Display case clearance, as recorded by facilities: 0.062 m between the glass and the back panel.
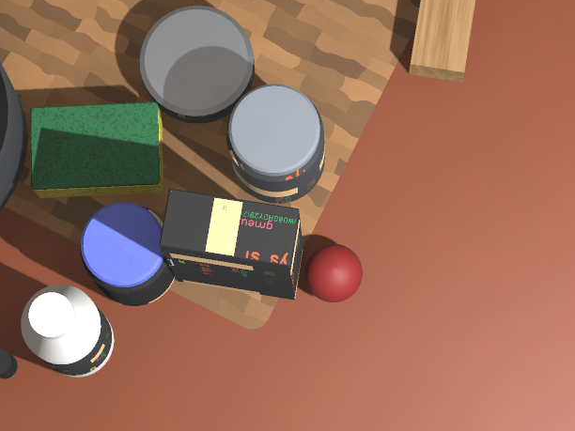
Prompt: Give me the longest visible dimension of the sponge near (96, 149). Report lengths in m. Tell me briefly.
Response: 0.1 m, roughly.

